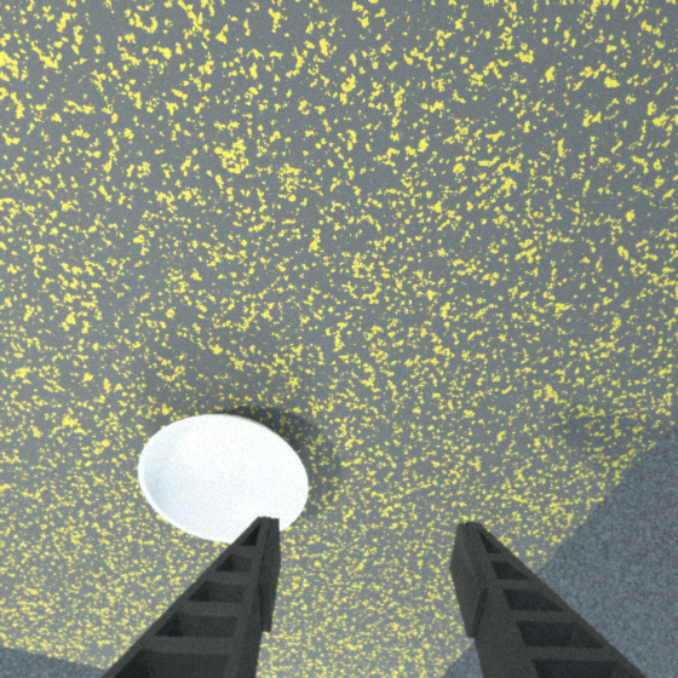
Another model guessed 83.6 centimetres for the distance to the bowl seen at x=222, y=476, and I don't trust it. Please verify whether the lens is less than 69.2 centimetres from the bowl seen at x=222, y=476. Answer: Yes.
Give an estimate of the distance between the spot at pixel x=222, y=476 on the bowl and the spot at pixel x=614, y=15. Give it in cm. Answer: 31.7
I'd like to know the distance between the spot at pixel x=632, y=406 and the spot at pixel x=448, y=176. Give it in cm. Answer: 18.4
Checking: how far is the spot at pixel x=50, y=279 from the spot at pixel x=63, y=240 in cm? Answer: 2.5
